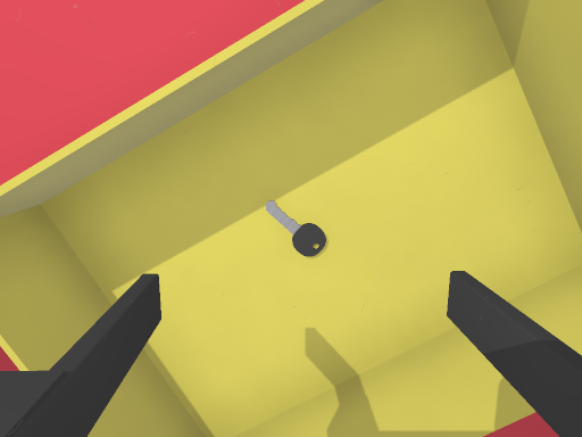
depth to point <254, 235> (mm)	257
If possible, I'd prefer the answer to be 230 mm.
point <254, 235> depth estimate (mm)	257
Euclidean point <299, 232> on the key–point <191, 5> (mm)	144
